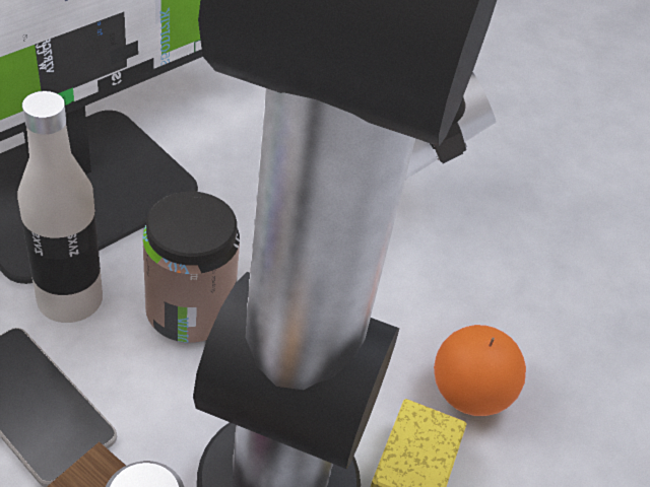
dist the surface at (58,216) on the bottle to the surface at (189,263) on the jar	111 mm
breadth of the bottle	58 mm
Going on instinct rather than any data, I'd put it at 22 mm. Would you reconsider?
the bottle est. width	58 mm
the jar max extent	138 mm
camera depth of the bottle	735 mm
